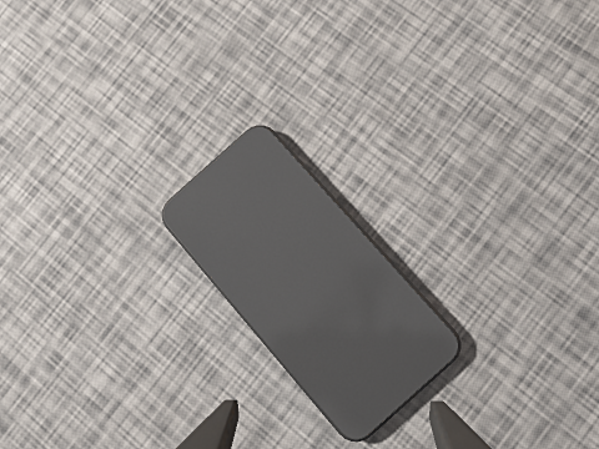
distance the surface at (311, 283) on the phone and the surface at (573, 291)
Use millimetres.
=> 122 millimetres
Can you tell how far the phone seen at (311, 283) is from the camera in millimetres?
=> 239 millimetres
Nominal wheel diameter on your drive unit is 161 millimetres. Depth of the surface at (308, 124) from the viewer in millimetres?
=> 255 millimetres
